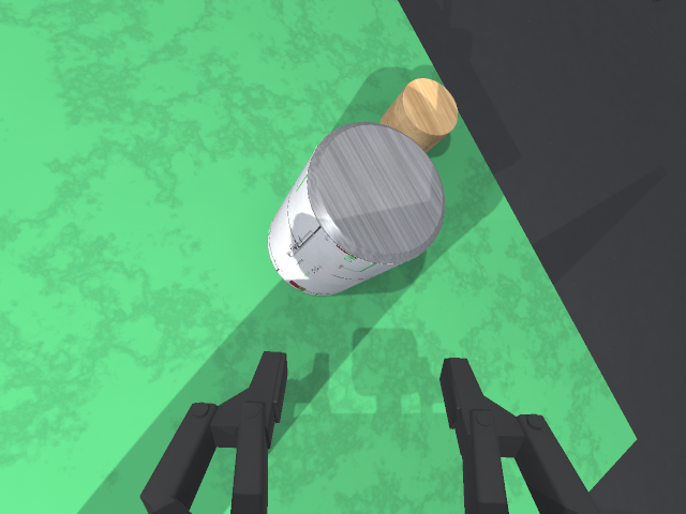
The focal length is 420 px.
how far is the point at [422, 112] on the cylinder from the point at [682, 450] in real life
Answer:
Roughly 198.3 centimetres.
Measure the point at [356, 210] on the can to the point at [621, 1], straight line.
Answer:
Around 280.9 centimetres.
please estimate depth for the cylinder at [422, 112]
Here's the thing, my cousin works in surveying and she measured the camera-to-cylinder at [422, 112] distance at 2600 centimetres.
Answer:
Roughly 31 centimetres. The 2600 centimetres figure must have the wrong number or unit.
